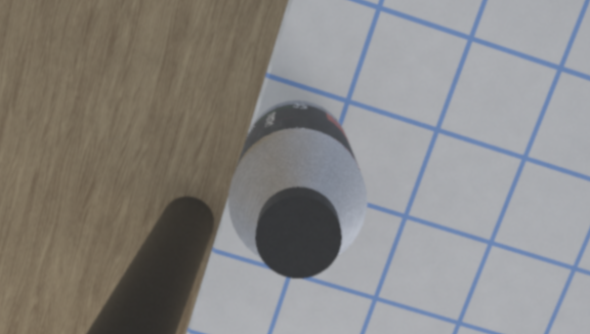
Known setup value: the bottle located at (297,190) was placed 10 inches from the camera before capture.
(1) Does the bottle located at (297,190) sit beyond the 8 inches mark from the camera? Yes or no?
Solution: Yes.
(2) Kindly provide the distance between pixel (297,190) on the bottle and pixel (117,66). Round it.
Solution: About 39 inches.
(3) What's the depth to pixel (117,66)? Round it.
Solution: About 47 inches.
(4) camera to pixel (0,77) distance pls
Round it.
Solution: About 47 inches.
